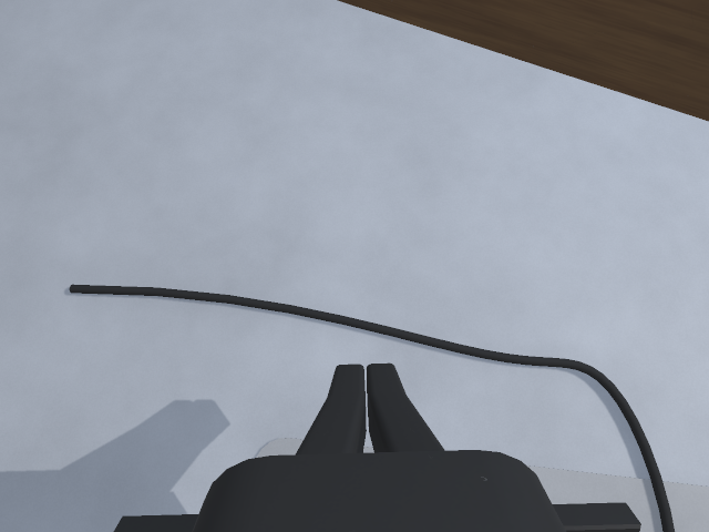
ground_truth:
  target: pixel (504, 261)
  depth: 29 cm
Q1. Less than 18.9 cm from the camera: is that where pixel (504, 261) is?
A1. no

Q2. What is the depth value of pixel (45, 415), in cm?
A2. 26.5 cm

